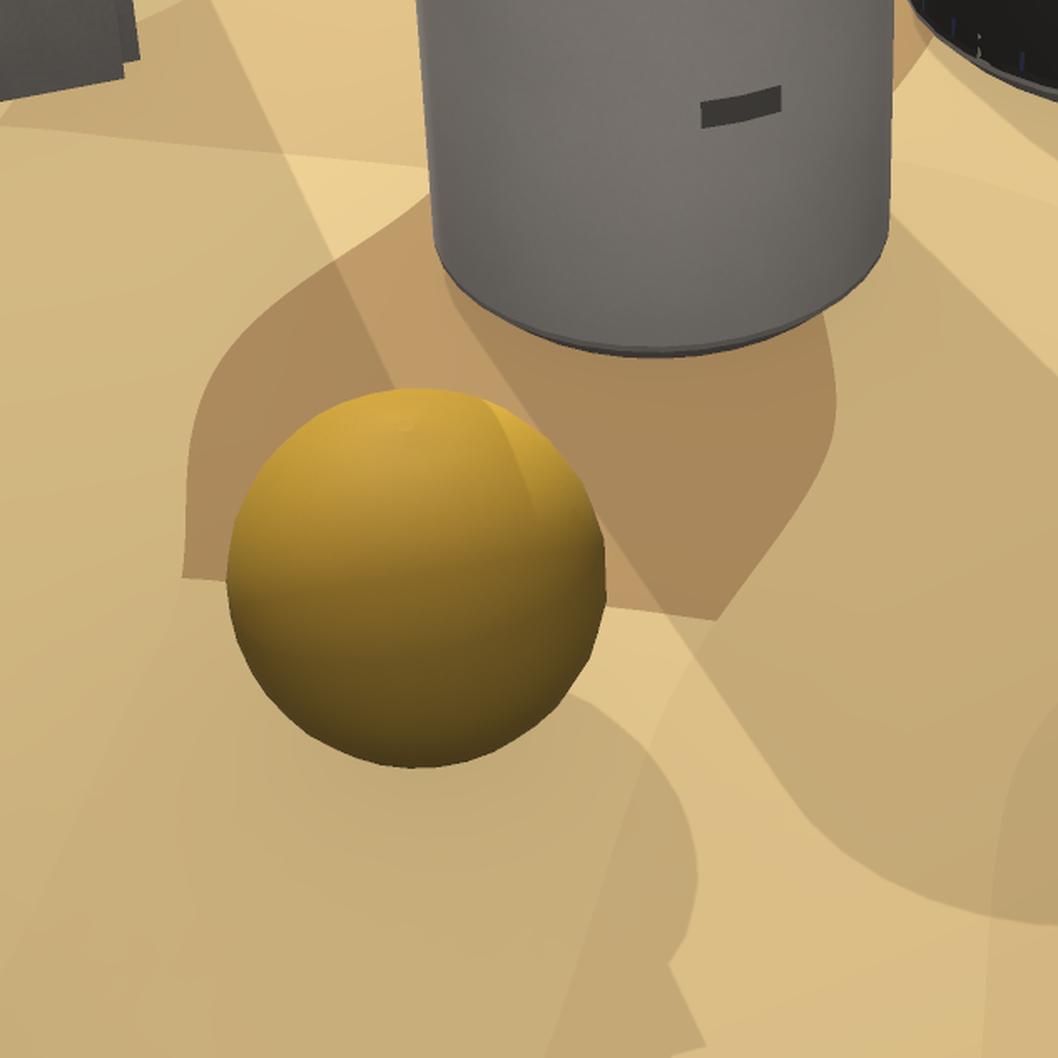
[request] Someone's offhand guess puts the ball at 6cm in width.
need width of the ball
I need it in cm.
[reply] 4cm
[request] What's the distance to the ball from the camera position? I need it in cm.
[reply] 39cm
